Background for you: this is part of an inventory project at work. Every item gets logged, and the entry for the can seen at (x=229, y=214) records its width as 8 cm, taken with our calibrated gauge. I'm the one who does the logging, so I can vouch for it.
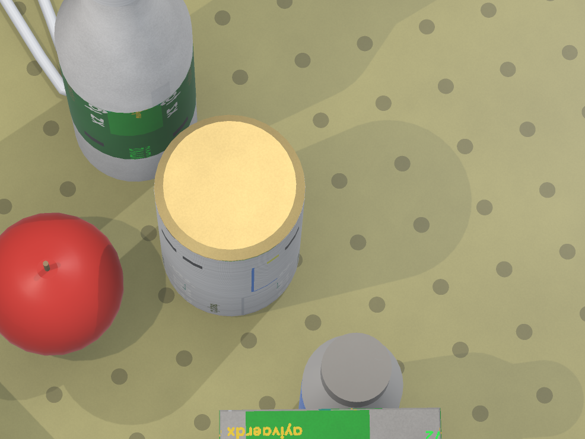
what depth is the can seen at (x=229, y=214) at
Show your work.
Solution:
Real size = 8.0 cm, as given
Endpoints: (157, 224), (303, 207)
Size in pixels = √((303 - 157)² + (224 - 207)²) = 147 px
Focal length ≈ 2530 px
Depth = focal length × real size / size in pixels = 2530 × 8.0 / 147 = 137.7 cm
